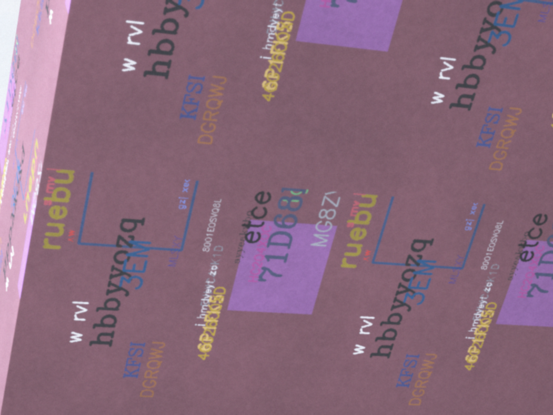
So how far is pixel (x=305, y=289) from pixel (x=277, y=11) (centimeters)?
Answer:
6.5
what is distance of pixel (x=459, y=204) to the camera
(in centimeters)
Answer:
30.3
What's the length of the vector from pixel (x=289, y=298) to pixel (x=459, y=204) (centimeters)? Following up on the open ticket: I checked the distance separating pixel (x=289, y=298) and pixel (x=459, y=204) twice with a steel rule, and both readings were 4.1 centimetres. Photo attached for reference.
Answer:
4.1
